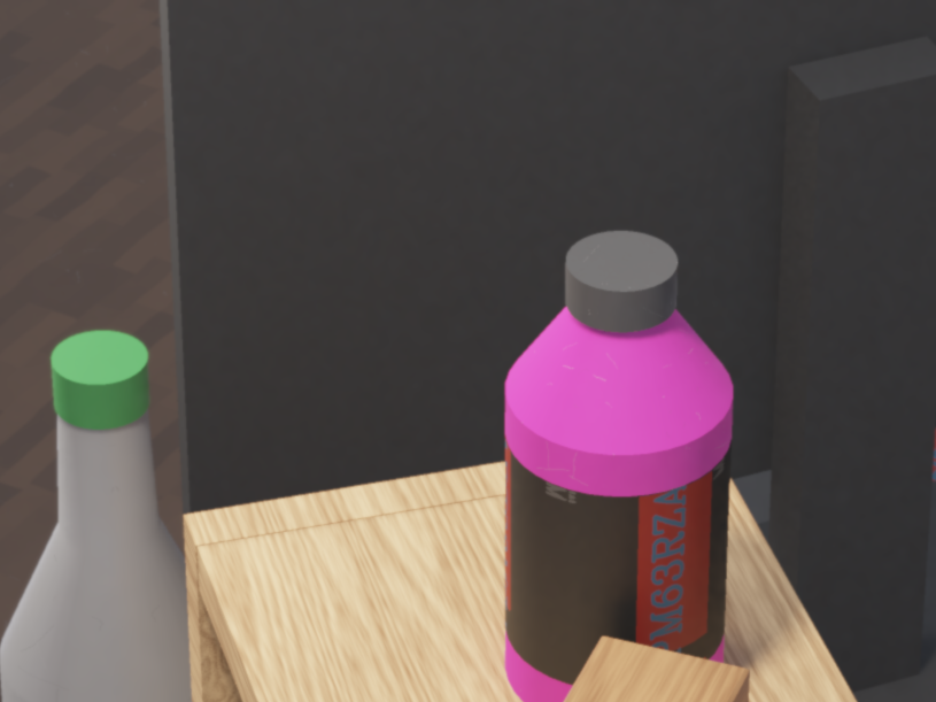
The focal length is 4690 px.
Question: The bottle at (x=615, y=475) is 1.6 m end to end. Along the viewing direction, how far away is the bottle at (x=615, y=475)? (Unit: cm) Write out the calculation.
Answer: 1.6 m can't be right, so I'll go by the picture.
True size ≈ 11.3 cm
Endpoints: (617, 639), (619, 231)
Apparent size = √((619 − 617)² + (639 − 231)²) = 408 px
Depth = focal length × true size ÷ apparent size = 4690 × 11.3 ÷ 408 = 129.9 cm
